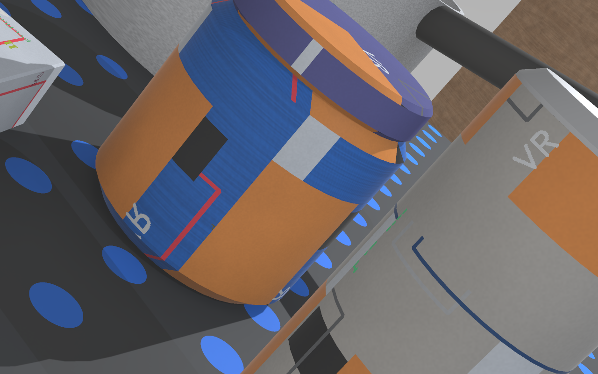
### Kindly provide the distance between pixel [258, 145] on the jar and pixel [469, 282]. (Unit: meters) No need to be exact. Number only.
0.12

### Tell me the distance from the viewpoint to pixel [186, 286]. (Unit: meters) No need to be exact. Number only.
0.31

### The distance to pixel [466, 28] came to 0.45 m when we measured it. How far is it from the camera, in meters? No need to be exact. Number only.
0.45

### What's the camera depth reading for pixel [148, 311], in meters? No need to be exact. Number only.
0.28

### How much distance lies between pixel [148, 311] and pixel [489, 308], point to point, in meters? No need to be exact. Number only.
0.13

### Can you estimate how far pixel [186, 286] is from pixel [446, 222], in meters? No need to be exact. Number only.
0.14

